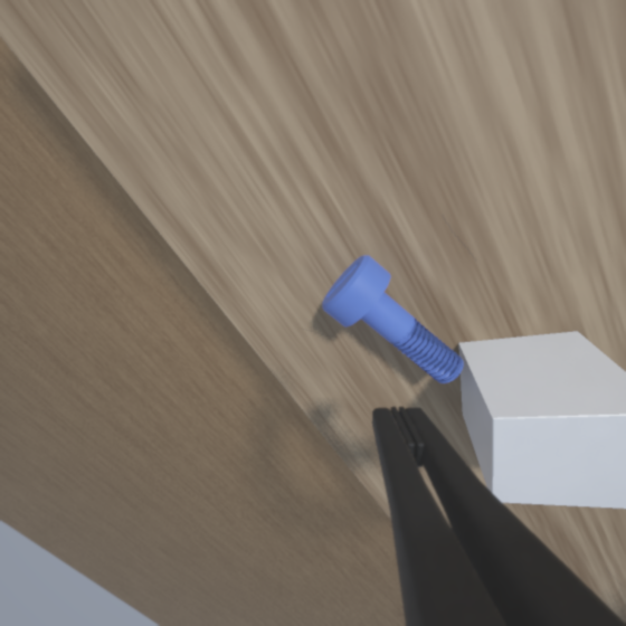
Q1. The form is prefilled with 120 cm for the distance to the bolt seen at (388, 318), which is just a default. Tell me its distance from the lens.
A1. around 14.9 cm

